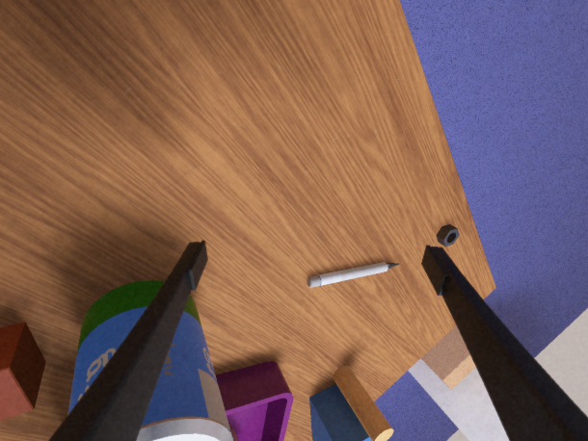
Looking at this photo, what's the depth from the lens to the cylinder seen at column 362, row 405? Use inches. 13
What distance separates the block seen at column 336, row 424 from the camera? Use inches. 13
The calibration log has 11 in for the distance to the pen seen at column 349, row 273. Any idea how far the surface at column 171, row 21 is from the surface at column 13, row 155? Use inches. 4
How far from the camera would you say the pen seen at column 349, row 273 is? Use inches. 11
